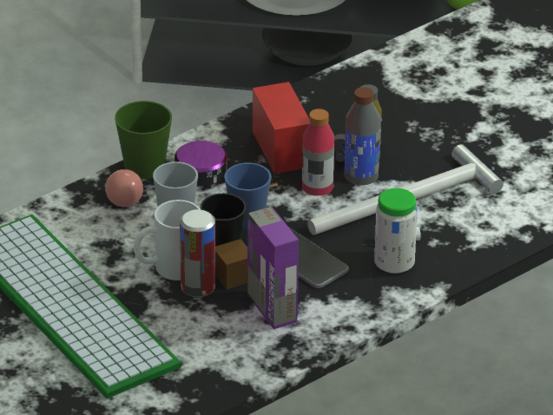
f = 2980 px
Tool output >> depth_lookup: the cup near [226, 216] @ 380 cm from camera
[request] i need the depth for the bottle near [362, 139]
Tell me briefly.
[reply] The scene depth at the bottle near [362, 139] is 387 cm.
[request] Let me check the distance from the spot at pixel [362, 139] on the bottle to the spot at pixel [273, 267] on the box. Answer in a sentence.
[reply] The spot at pixel [362, 139] on the bottle and the spot at pixel [273, 267] on the box are 32 cm apart.
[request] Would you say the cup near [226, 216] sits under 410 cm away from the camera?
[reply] yes
